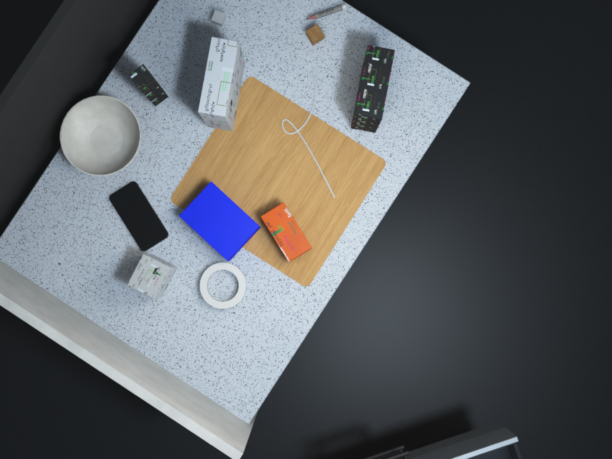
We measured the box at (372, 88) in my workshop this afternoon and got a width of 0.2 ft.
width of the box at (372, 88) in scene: 0.2 ft.
